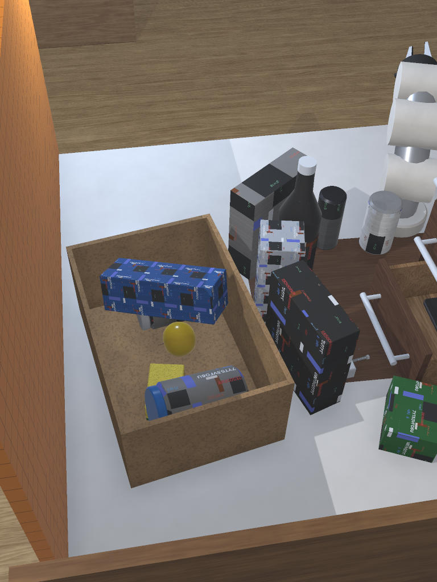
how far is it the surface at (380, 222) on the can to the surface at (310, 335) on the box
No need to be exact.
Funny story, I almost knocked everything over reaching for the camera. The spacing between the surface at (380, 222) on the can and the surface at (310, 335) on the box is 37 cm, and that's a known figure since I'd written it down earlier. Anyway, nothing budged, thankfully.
It's 37 cm, as stated.
